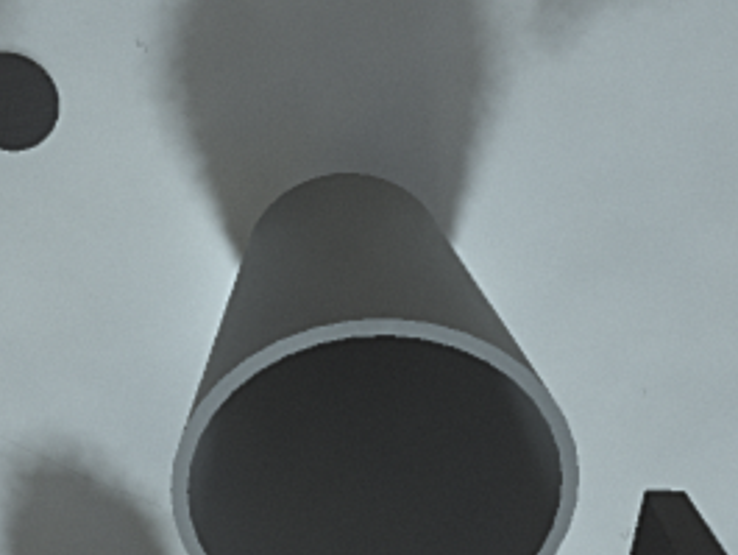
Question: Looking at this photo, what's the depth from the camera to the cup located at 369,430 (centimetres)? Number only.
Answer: 26.1

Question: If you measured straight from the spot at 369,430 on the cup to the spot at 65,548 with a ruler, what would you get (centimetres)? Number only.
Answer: 11.3

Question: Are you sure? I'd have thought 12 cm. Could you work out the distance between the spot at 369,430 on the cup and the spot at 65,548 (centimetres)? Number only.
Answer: 11.3

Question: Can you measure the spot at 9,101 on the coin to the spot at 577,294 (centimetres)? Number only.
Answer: 15

